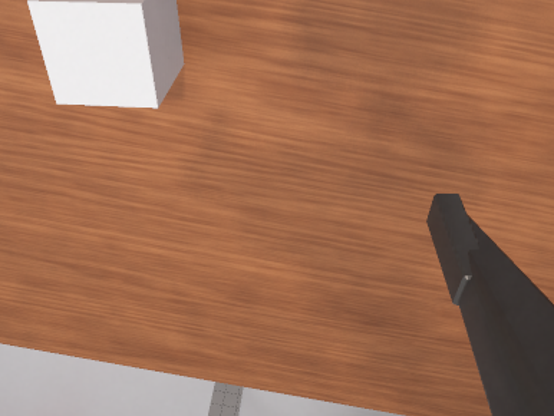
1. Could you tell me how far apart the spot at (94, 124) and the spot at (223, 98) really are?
Looks like 9.7 cm.
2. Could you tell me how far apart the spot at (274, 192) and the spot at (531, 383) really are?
Roughly 32 cm in a straight line.
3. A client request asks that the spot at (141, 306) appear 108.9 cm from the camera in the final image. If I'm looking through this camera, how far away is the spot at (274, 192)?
Close to 38.7 cm.
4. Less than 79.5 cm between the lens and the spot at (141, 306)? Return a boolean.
true
